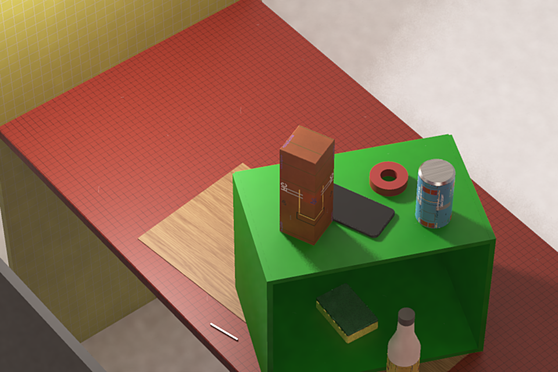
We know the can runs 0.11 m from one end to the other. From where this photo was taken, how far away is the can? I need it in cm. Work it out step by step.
Physical size ~ 11.0 cm (given)
Edges: (432, 228), (438, 159)
Size in the image = sqrt((438 - 432)**2 + (228 - 159)**2) = 69 px
Focal length ~ 2050 px
Distance from the camera = focal length * physical size / size in the image = 2050 * 11.0 / 69 = 326.8 cm
